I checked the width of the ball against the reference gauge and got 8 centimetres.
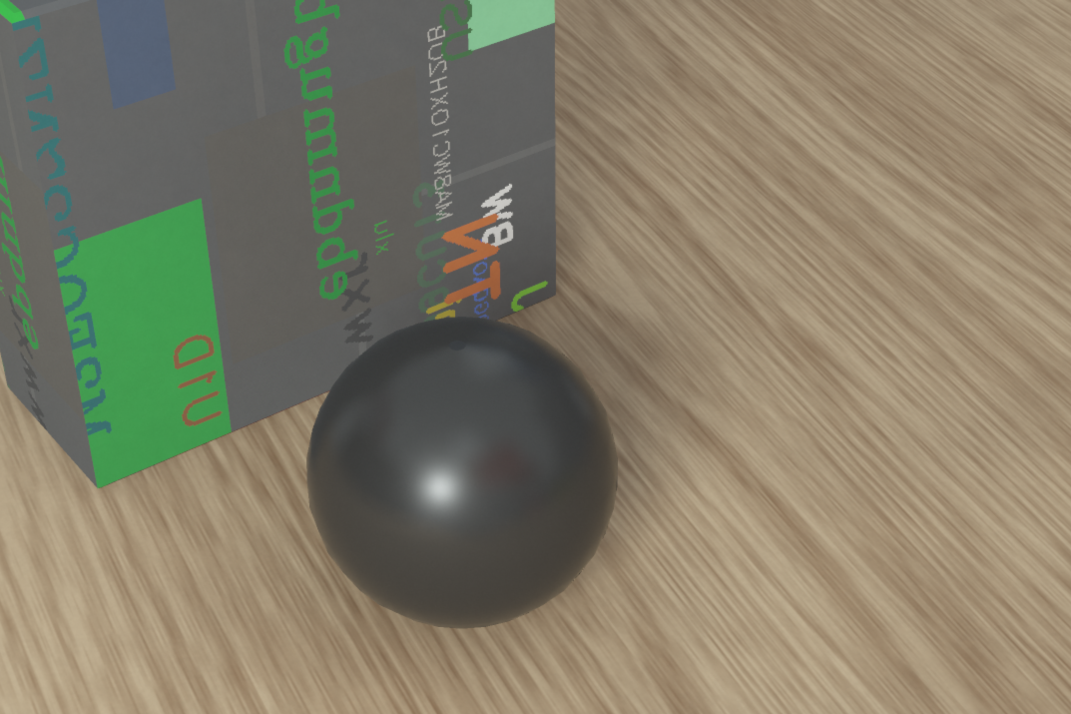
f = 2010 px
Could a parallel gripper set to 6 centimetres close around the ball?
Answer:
No
